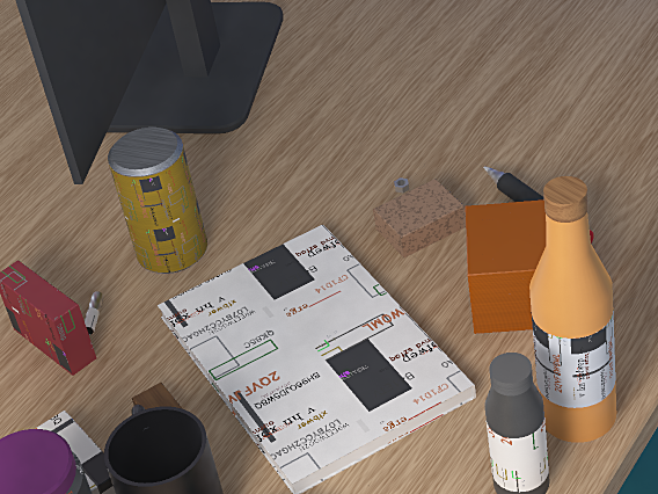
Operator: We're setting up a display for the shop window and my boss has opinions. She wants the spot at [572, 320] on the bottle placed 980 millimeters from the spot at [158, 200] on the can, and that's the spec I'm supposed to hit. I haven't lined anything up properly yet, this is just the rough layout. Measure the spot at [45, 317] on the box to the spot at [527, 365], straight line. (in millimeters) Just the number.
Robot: 426
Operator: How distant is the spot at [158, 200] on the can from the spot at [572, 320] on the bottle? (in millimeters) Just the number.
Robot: 411
